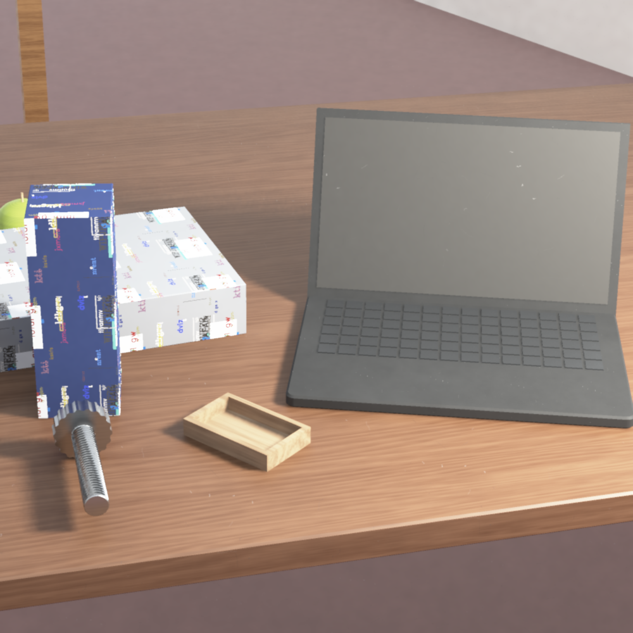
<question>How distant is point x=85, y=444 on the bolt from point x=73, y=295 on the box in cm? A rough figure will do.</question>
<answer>13</answer>
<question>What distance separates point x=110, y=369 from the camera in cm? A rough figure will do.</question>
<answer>127</answer>
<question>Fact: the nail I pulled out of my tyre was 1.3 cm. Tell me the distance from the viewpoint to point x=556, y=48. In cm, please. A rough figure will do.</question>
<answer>467</answer>
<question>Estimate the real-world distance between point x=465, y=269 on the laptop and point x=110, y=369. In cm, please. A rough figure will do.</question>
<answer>39</answer>
